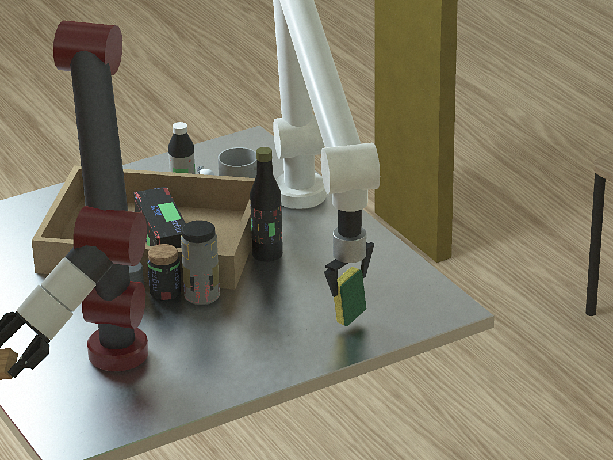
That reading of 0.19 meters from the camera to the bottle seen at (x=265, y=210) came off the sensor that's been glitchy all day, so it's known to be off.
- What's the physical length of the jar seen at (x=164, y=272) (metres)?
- 0.11 meters
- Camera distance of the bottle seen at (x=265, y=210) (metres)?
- 3.72 meters
